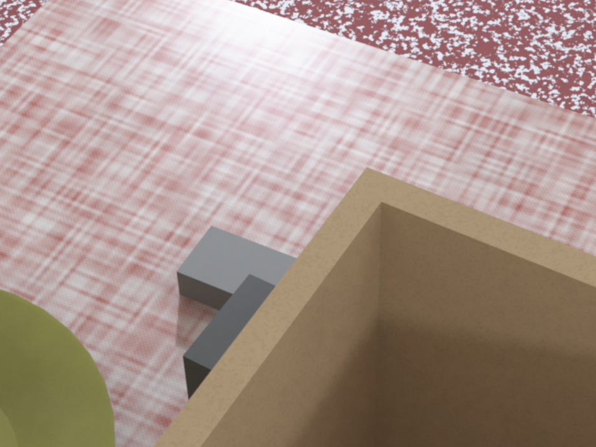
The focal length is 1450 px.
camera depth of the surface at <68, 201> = 0.739 m
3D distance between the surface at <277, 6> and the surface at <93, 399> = 1.539 m
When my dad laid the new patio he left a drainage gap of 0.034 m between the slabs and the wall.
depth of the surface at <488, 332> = 0.519 m
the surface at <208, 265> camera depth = 0.685 m
